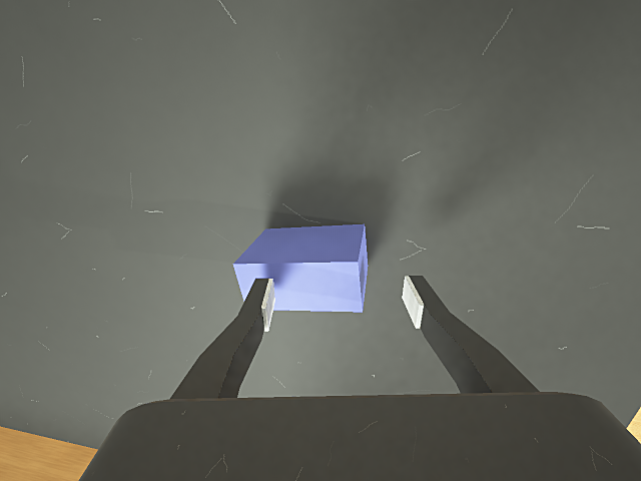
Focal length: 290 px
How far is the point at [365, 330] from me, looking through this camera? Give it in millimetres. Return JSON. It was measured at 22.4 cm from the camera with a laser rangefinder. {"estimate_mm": 224}
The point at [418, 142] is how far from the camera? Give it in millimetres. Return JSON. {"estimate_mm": 159}
